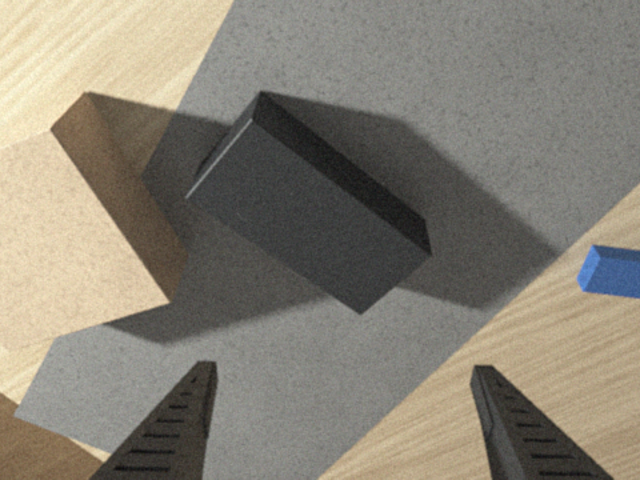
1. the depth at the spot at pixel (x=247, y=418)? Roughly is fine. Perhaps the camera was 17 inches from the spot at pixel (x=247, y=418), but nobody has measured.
18 inches from the camera.
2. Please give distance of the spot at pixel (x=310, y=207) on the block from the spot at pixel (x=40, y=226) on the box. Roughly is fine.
They're about 5 inches apart.
